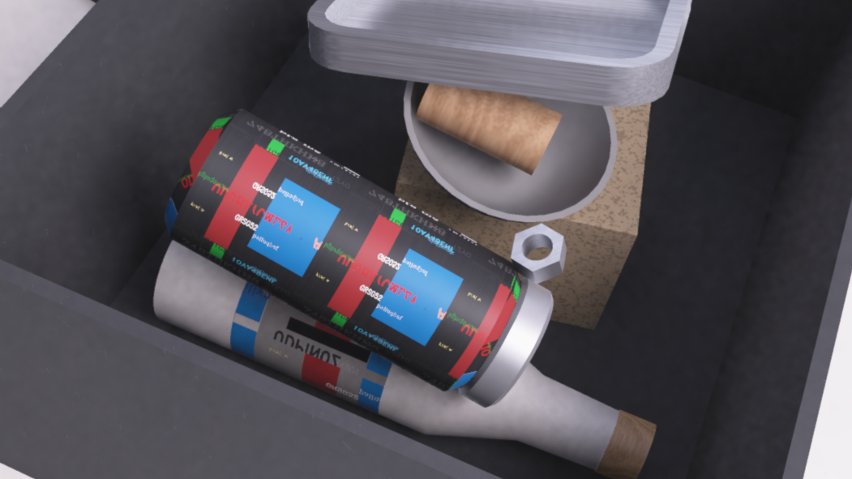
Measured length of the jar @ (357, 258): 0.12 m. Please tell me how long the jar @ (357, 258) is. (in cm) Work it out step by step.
Actual size = 12.0 cm (given)
So the length is 12.0 cm.
